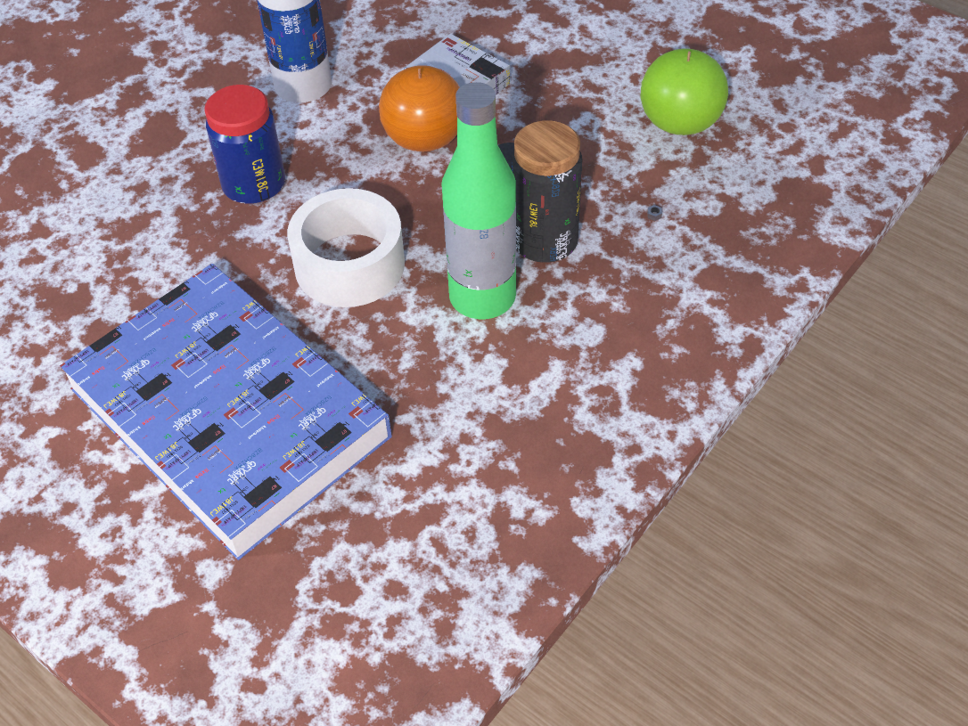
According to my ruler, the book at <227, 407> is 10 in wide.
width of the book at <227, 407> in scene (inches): 10
